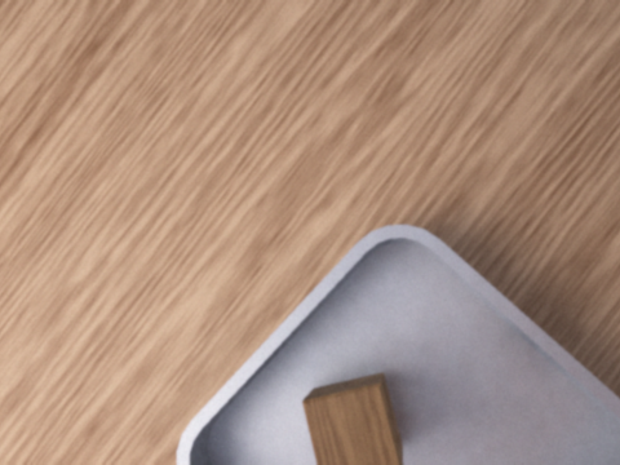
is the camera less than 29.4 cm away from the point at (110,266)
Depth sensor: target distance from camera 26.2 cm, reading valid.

Yes

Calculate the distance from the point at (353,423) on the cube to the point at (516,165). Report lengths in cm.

Around 12.8 cm

